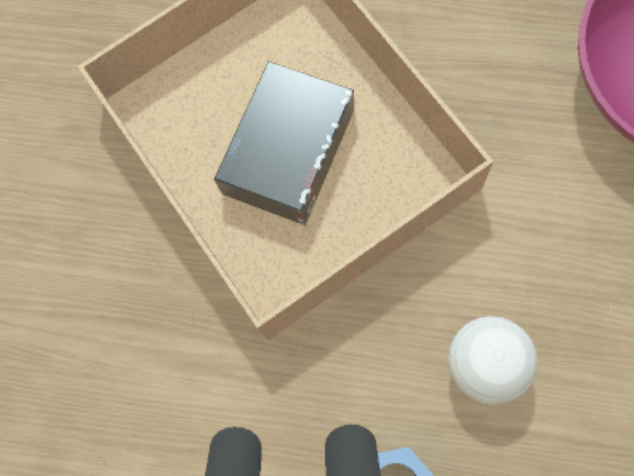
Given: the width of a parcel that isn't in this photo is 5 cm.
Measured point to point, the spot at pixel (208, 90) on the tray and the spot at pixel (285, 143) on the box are 6.6 cm apart.
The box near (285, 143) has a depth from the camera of 38.9 cm.
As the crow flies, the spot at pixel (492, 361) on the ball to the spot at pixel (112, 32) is 27.5 cm.
